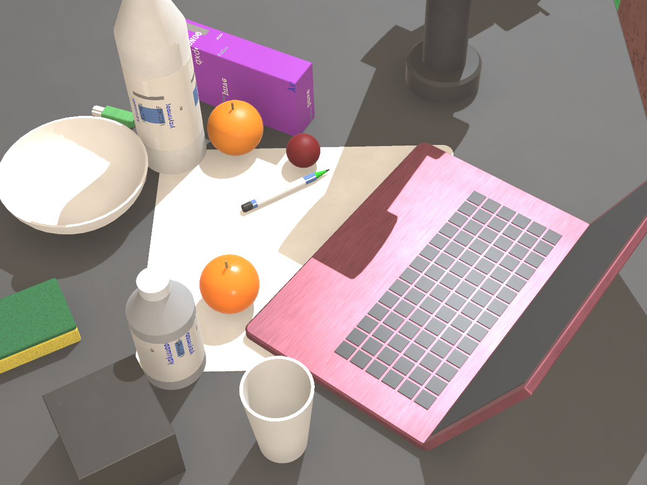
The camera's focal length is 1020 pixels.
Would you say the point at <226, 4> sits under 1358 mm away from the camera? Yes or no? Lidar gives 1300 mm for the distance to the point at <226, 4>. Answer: Yes.
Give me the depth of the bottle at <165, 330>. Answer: 875 mm.
